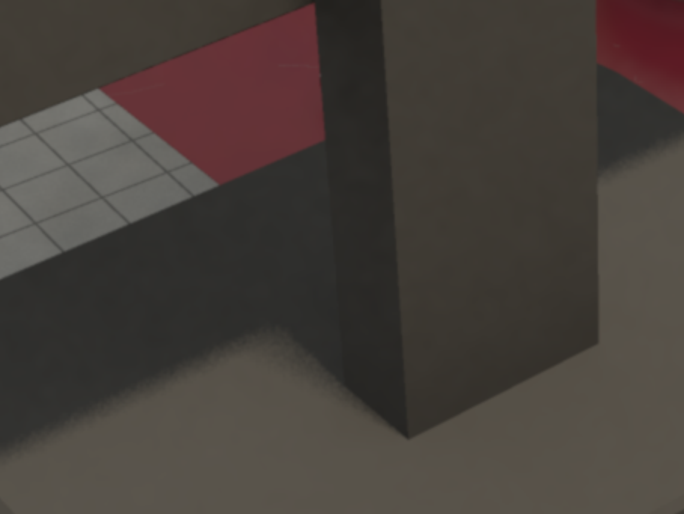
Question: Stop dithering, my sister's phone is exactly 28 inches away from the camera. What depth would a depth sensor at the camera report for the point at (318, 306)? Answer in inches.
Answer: It's 24.3 inches away.

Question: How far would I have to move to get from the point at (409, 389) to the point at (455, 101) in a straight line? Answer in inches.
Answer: Looks like 2.8 inches.

